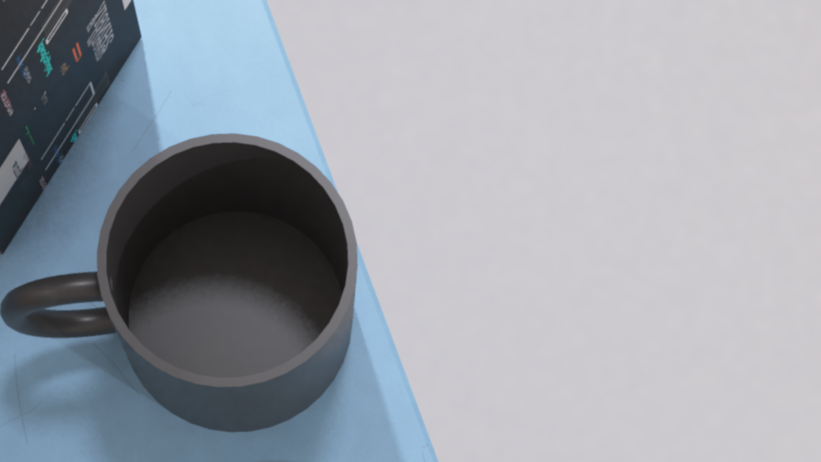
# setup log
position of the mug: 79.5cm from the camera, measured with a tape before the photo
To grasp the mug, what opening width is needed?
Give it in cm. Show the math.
Depth = 79.5 cm (your figure)
Endpoints: (106, 215), (349, 343)
Apparent size = sqrt((349 - 106)**2 + (343 - 215)**2) = 275 px
Focal length ~ 2150 px
Actual size = depth * apparent size / focal length = 79.5 * 275 / 2150 = 10.2 cm
